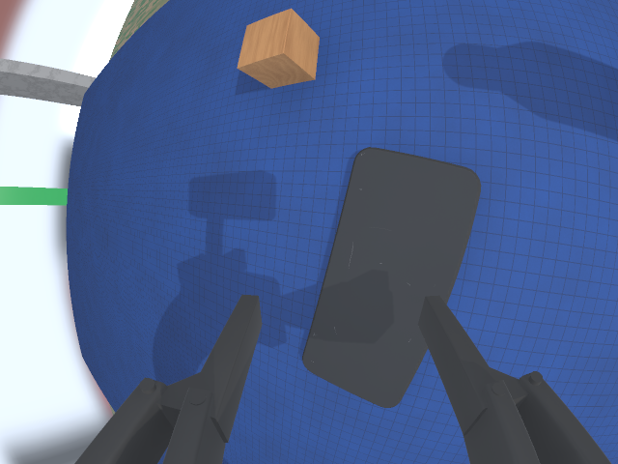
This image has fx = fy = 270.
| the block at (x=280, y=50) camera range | 13.5 centimeters |
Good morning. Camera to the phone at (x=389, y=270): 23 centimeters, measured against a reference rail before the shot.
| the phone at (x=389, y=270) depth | 23 centimeters |
